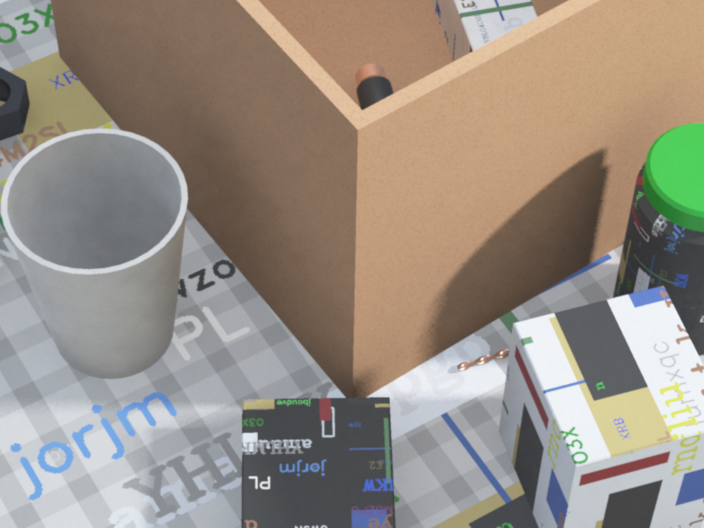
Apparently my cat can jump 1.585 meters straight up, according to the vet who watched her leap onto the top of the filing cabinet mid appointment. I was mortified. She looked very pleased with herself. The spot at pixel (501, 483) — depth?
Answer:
0.993 meters.
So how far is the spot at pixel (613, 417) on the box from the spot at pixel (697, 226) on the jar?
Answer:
0.11 meters.
